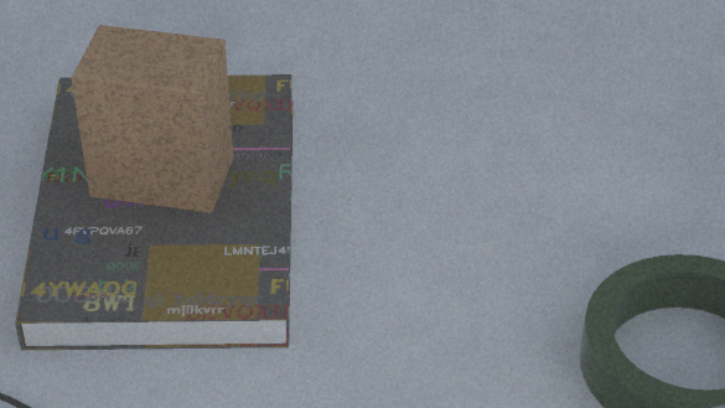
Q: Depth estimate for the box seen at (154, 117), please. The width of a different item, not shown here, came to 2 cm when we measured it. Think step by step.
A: Physical size ≈ 8.0 cm
Edges: (77, 109), (231, 127)
Size in the image = √((231 - 77)² + (127 - 109)²) = 155 px
Focal length ≈ 1610 px
Distance = focal length · physical size / size in the image = 1610 · 8.0 / 155 = 83.1 cm
